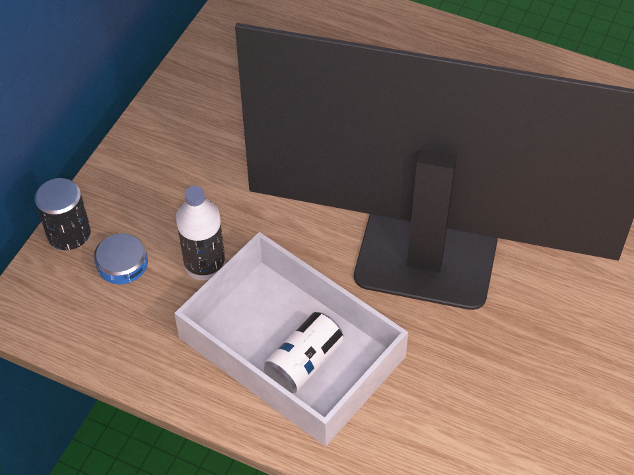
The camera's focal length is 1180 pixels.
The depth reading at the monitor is 1.73 m.
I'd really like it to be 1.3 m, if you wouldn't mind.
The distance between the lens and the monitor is 1.73 m.
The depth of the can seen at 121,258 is 1.93 m.
